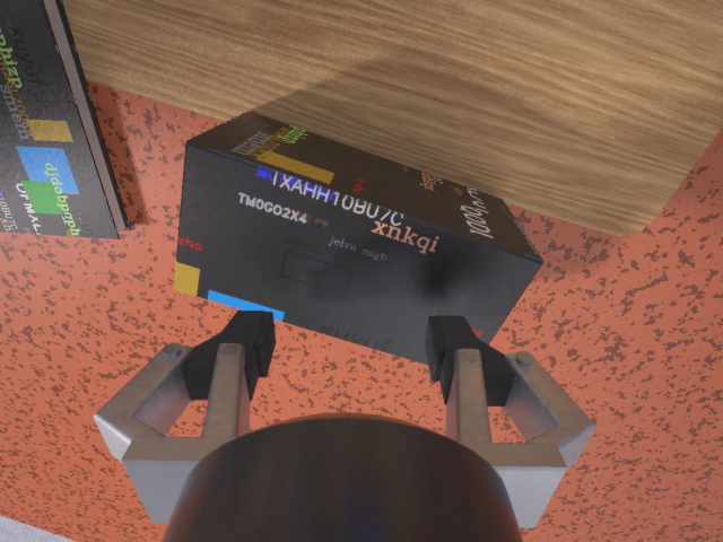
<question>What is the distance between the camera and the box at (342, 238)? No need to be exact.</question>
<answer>13 cm.</answer>
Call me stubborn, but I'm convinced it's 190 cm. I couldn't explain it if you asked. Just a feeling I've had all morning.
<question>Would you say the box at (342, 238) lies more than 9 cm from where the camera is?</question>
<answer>Yes.</answer>
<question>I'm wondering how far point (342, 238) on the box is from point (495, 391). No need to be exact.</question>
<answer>6 cm.</answer>
